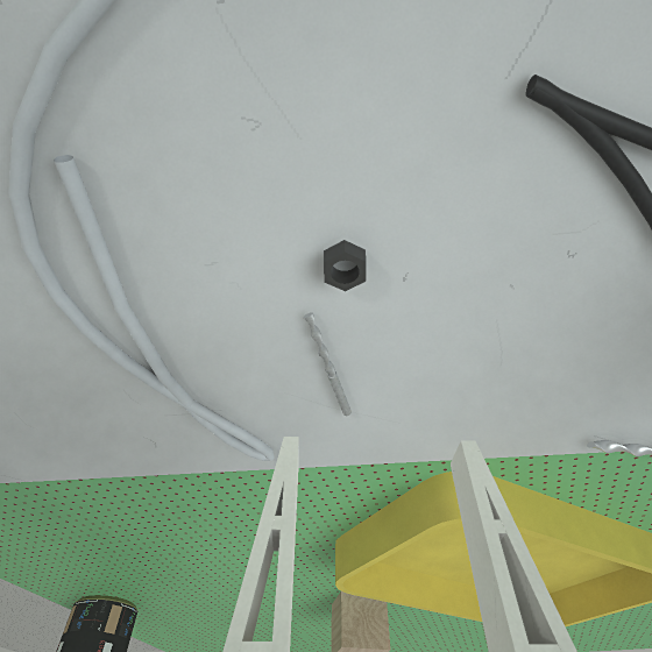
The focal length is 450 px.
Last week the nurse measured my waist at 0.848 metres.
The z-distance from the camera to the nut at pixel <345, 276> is 0.178 metres.
